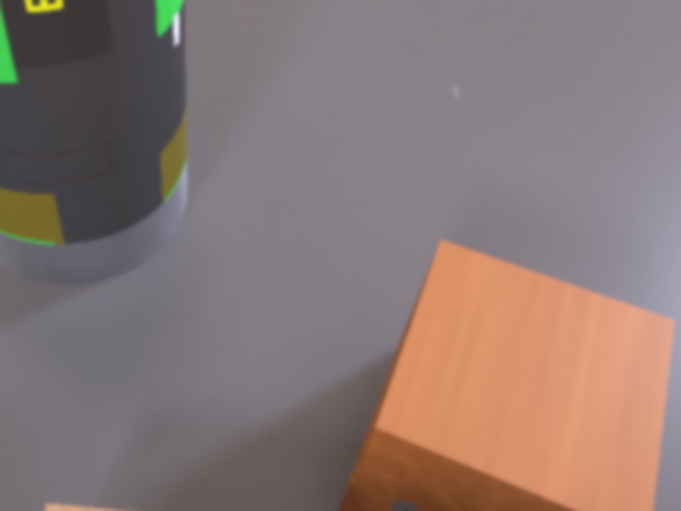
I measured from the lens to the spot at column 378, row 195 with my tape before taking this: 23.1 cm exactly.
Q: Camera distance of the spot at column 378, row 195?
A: 23.1 cm.
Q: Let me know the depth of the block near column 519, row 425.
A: 14.5 cm.
